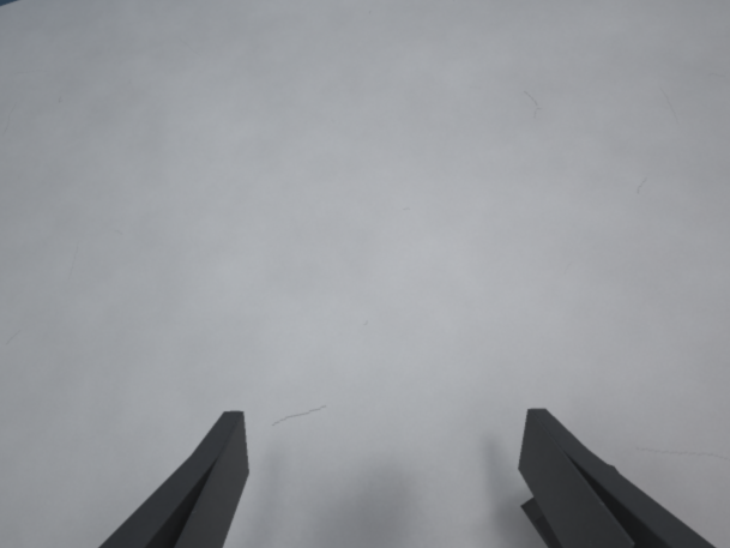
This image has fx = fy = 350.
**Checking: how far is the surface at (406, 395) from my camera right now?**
148 mm

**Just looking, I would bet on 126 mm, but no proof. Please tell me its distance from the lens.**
148 mm

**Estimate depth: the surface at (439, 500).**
133 mm

